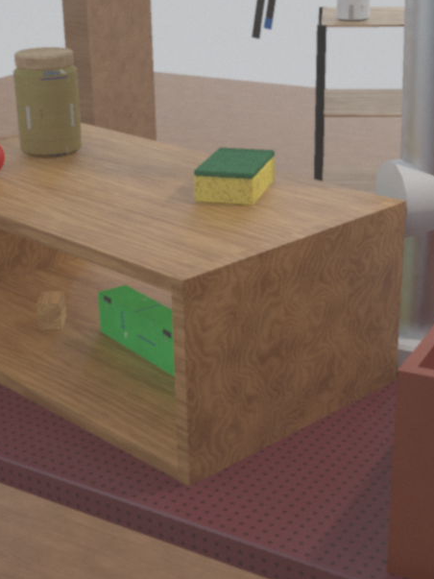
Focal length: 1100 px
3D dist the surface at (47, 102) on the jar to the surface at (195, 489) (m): 0.493
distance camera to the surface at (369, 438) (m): 1.02
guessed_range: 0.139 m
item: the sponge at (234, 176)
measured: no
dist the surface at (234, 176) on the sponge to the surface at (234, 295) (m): 0.17
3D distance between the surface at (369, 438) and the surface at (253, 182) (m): 0.264
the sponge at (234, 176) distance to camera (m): 1.052
